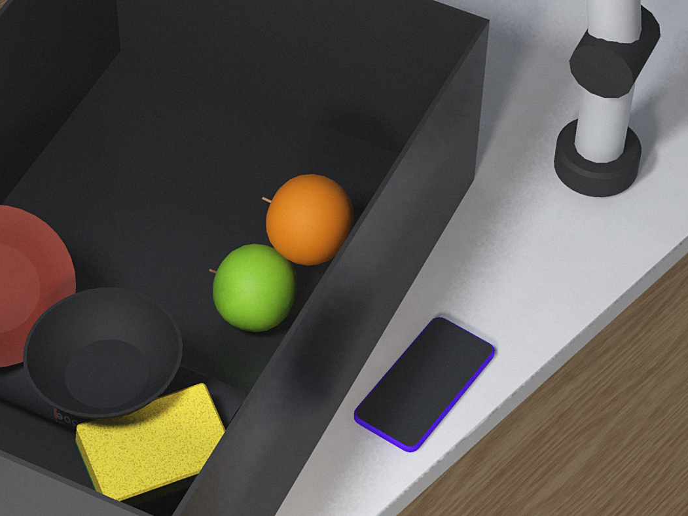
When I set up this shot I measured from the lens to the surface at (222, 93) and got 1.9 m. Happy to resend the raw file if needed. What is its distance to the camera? Depth: 1.9 m.
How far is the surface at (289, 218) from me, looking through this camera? The camera is 1.67 m from the surface at (289, 218).
